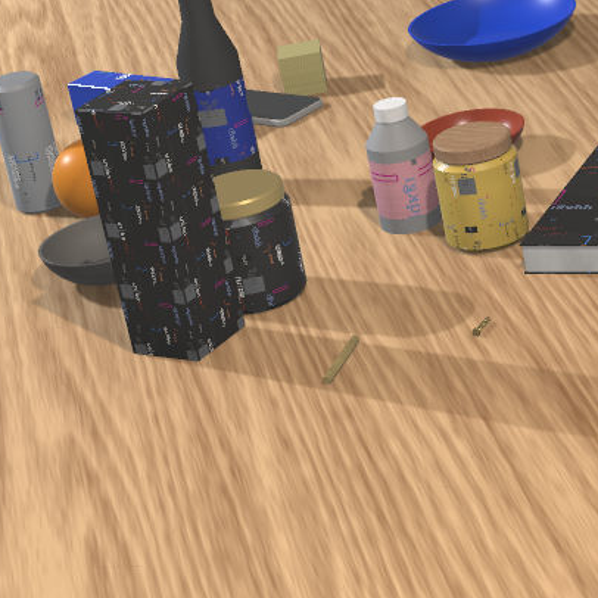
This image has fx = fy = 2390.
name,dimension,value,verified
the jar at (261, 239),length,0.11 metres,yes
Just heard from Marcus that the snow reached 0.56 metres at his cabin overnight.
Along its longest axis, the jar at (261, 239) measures 0.11 metres.
